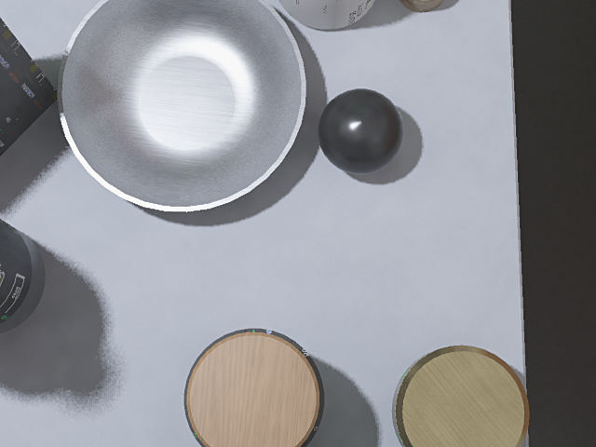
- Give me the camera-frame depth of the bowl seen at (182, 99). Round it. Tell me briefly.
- It's about 77 centimeters away.
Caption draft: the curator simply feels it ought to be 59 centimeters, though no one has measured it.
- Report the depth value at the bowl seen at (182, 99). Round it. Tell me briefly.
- The camera is 77 centimeters from the bowl seen at (182, 99).
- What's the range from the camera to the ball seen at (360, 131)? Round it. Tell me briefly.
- About 72 centimeters from the camera.
